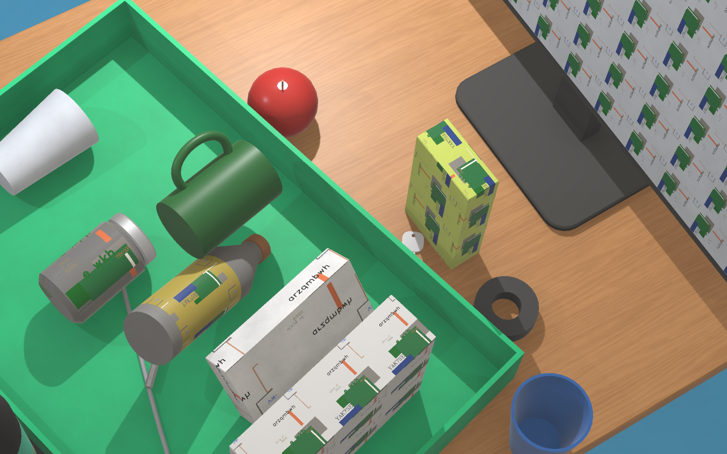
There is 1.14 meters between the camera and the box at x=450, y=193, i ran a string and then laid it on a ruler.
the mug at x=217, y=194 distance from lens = 1.15 meters.
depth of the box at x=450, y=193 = 1.14 meters.
